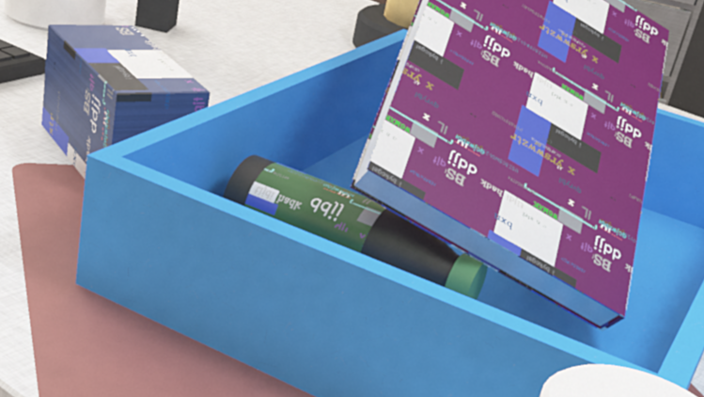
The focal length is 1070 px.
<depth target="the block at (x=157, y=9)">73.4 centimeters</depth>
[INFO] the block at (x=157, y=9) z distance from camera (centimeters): 73.4
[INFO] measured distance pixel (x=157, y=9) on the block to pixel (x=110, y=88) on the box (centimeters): 28.2
